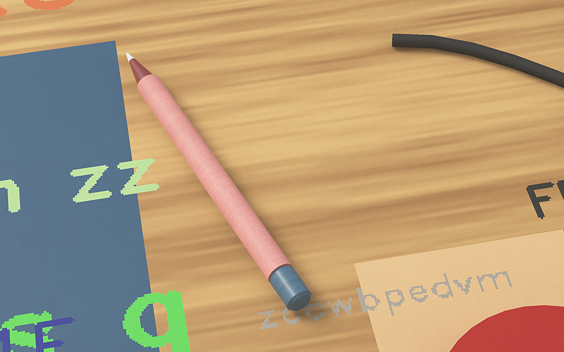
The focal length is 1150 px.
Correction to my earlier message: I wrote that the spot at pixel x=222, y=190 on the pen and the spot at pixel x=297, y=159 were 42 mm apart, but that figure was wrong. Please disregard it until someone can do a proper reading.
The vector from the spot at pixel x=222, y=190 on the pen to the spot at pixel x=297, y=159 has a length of 33 mm.
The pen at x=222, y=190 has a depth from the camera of 376 mm.
